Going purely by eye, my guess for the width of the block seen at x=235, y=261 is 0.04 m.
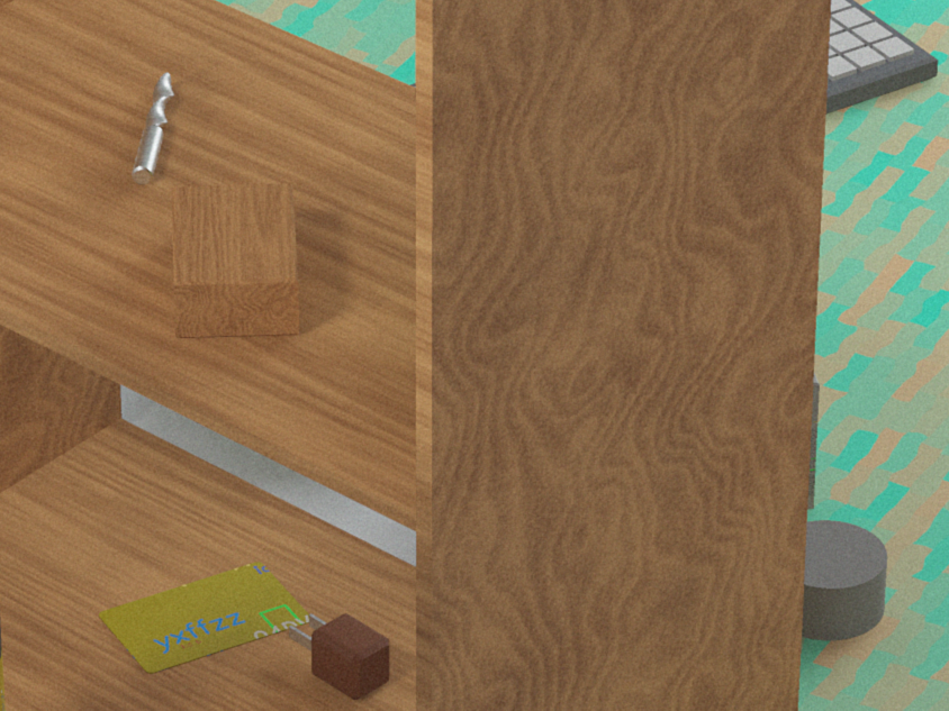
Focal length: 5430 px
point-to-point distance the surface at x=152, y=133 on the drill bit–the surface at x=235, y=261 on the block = 0.14 m
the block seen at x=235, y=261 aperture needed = 0.05 m
